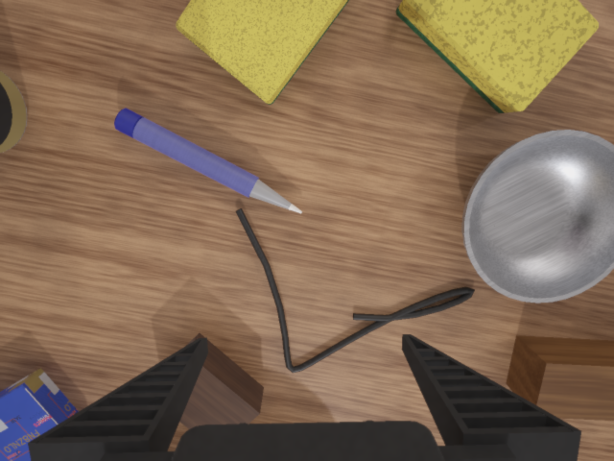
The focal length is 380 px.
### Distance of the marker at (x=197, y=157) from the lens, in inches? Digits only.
9.1

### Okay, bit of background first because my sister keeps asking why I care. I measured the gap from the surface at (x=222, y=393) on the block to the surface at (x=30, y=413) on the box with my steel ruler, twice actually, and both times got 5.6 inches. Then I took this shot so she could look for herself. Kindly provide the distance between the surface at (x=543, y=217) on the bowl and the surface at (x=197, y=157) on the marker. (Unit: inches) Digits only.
9.4

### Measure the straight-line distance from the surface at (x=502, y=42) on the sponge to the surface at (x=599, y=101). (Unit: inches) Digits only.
3.6

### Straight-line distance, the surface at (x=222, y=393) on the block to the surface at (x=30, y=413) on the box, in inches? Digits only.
5.6

